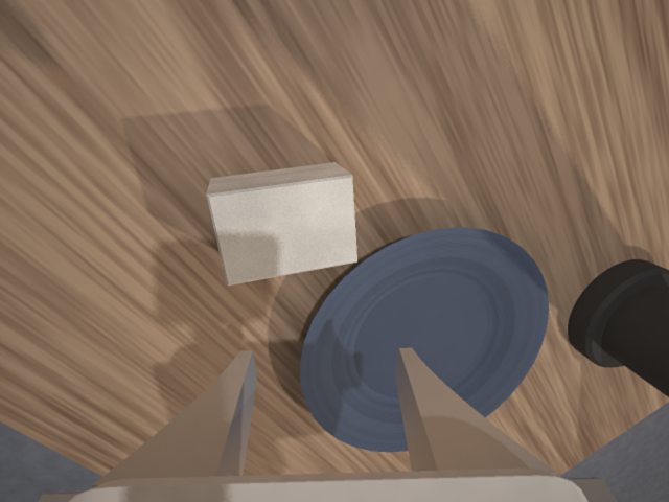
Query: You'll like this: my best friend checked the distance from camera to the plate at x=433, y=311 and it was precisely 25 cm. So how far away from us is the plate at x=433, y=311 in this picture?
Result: 25 cm
